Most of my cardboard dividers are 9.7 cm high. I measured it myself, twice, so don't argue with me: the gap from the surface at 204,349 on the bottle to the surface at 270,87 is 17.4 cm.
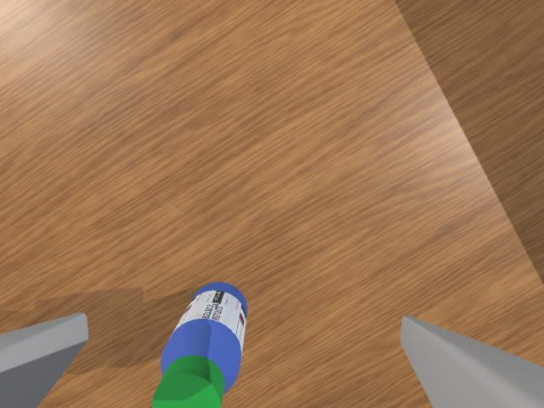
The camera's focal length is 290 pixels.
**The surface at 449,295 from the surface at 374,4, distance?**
About 22.6 cm

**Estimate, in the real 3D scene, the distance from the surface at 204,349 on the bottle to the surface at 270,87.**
17.4 cm

